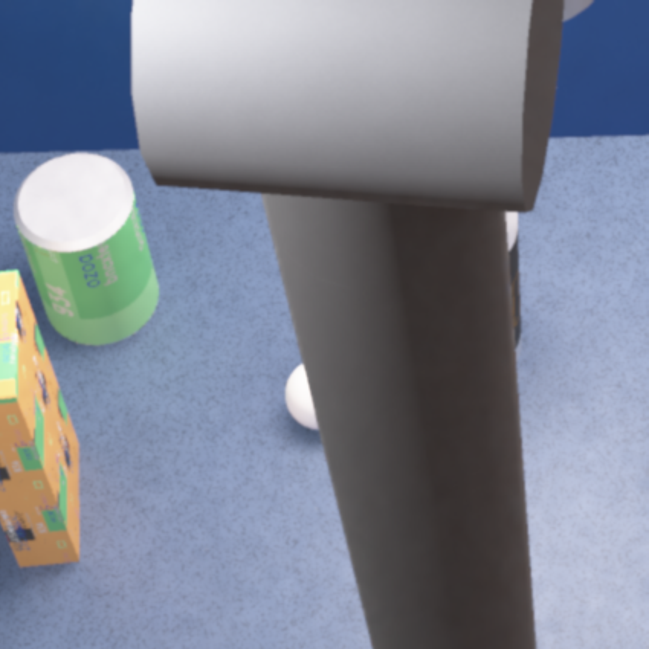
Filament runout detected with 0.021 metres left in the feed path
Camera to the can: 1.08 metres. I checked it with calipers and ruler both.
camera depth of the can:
1.08 metres
